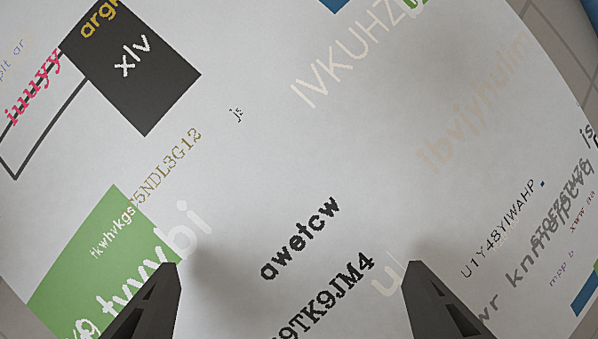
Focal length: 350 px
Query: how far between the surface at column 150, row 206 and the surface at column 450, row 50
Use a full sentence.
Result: The distance from the surface at column 150, row 206 to the surface at column 450, row 50 is 111 mm.
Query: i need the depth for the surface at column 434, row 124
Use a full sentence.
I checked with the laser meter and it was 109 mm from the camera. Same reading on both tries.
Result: The z-distance from the camera to the surface at column 434, row 124 is 109 mm.
